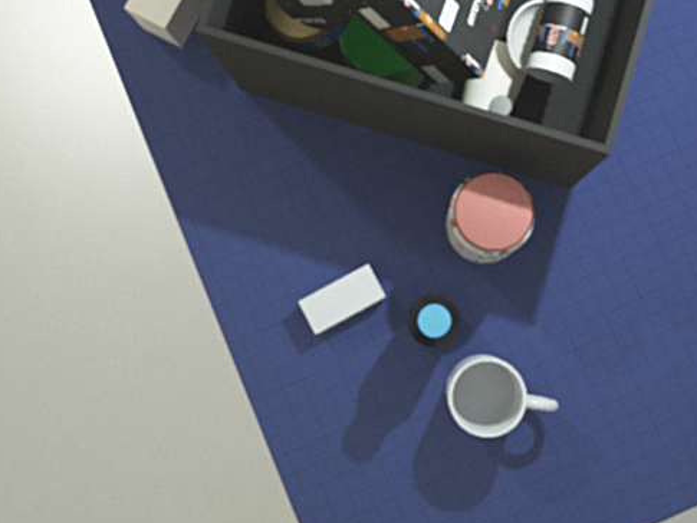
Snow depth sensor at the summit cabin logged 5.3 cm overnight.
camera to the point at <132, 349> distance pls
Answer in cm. 177.6 cm
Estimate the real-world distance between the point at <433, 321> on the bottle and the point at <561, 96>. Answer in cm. 31.7 cm
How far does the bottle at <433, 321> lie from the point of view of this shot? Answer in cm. 88.4 cm
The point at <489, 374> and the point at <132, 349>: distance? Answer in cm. 93.6 cm
